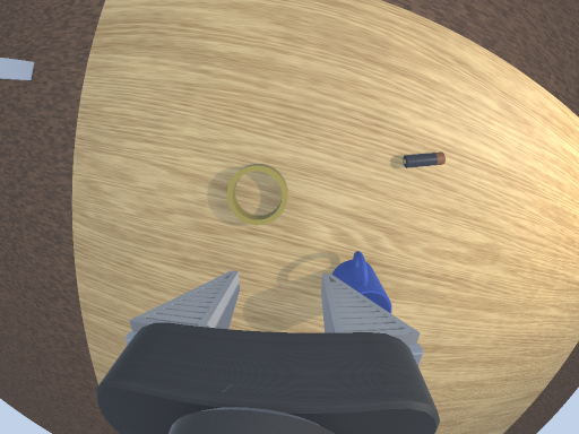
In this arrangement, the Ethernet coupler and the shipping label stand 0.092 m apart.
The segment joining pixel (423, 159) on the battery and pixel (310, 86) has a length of 0.21 m.
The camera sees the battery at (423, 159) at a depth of 0.418 m.
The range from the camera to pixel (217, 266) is 0.496 m.
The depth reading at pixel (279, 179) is 0.426 m.
